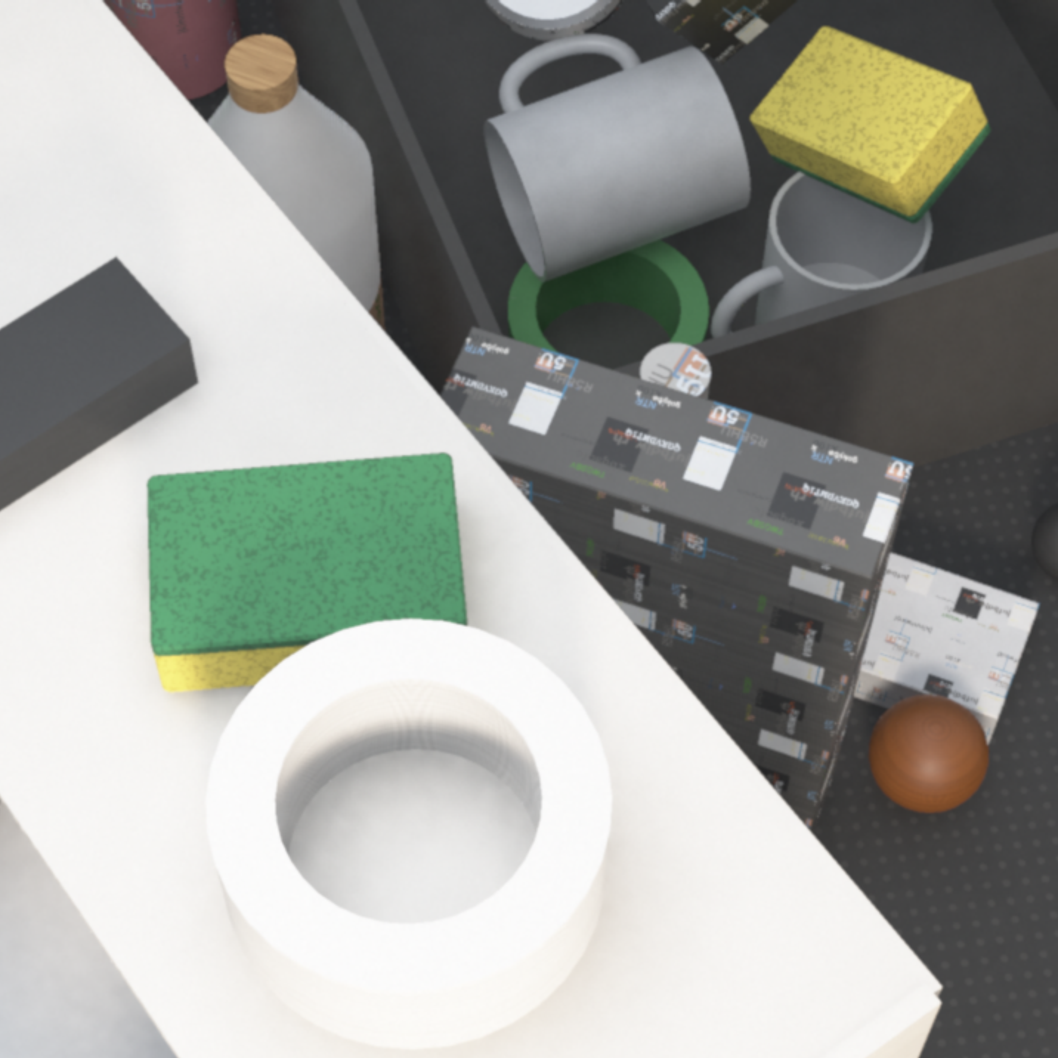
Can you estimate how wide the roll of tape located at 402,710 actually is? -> 113 millimetres.
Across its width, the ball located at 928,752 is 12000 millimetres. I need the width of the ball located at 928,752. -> About 55 millimetres, going by the photo. Is 12000 millimetres a typo?
